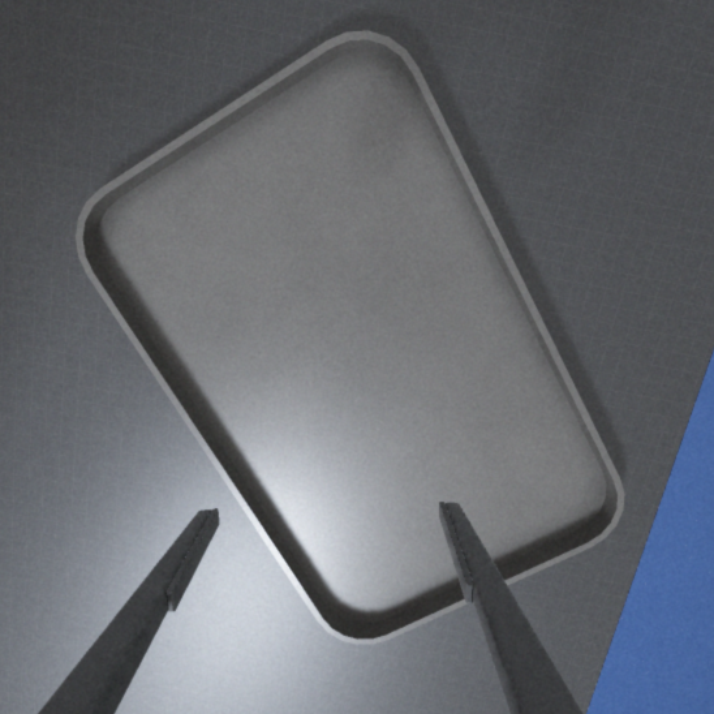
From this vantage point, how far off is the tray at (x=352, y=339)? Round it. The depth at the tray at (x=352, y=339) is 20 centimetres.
20 centimetres
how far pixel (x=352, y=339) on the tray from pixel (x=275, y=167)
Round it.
8 centimetres
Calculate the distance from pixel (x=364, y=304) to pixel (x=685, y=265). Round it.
13 centimetres
